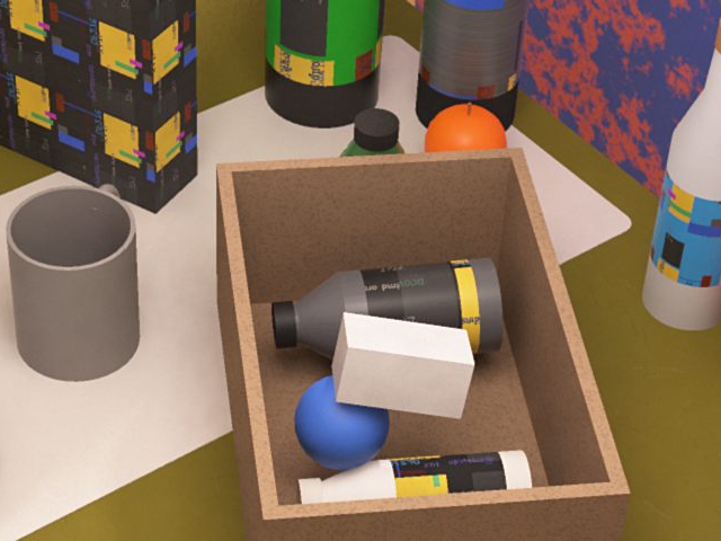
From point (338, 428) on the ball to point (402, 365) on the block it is 55 millimetres.
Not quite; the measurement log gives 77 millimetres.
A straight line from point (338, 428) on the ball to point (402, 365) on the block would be 77 millimetres long.
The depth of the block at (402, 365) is 1595 millimetres.
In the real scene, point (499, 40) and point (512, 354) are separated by 345 millimetres, point to point.
